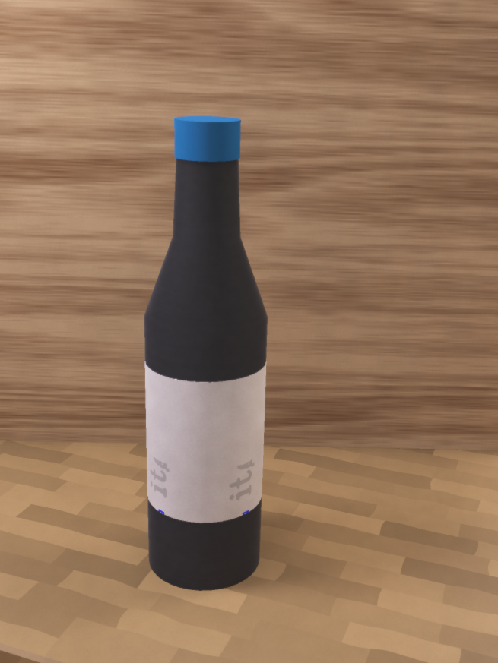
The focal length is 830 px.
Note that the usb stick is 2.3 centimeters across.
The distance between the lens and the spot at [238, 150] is 37.4 centimeters.
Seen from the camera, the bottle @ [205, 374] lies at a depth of 38.2 centimeters.
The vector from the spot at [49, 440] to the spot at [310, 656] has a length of 26.7 centimeters.
